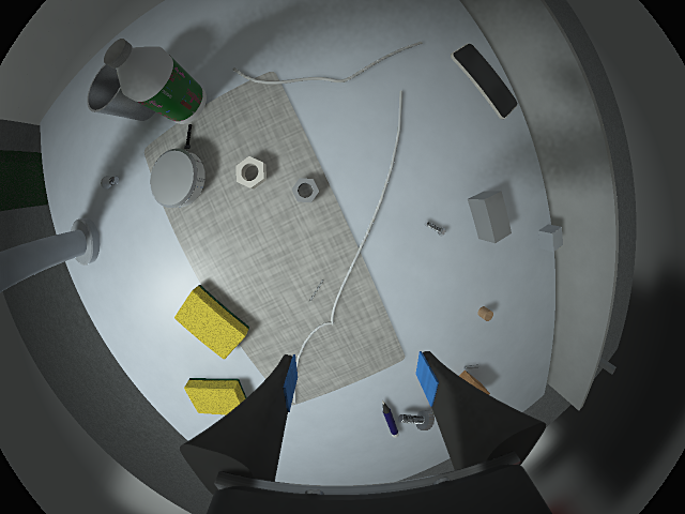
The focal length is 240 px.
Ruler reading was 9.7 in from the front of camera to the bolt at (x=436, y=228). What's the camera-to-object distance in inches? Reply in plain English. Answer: You said it's 9.7 in.
